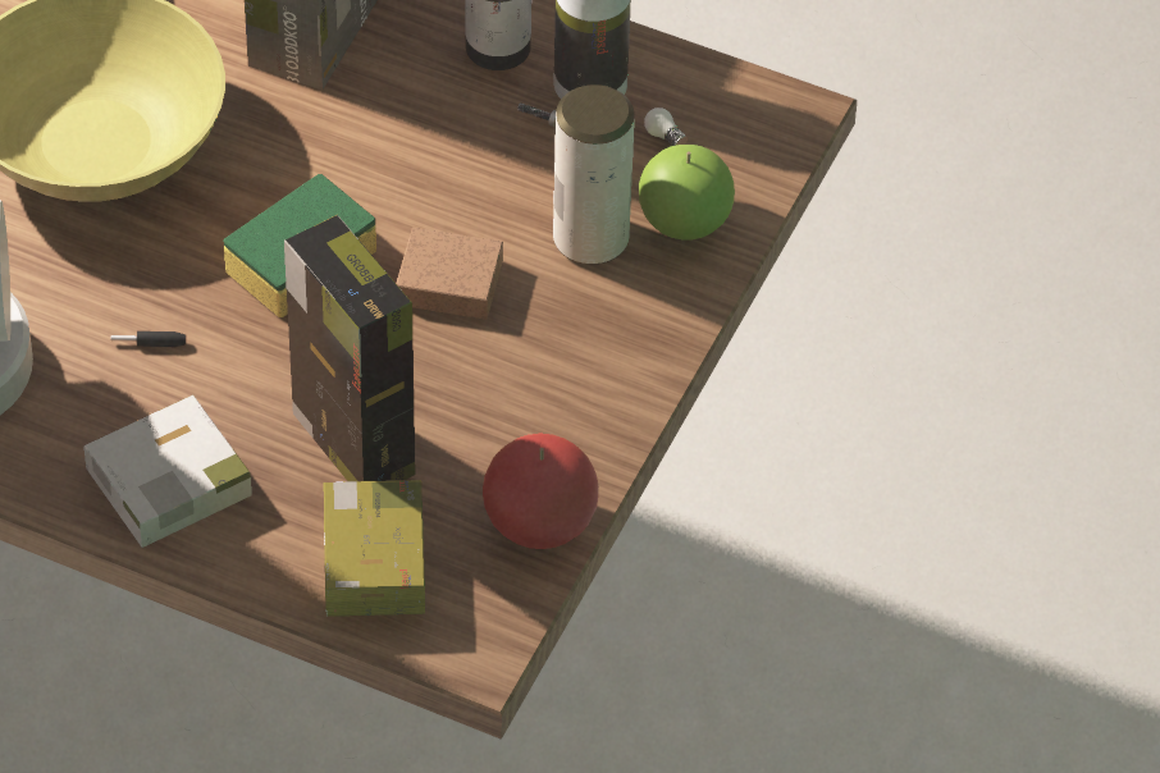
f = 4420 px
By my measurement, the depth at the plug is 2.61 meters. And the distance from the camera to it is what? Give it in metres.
2.61 meters
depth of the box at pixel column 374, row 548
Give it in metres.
2.49 meters
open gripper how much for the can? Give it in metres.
0.05 meters
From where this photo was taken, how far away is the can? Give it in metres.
2.59 meters
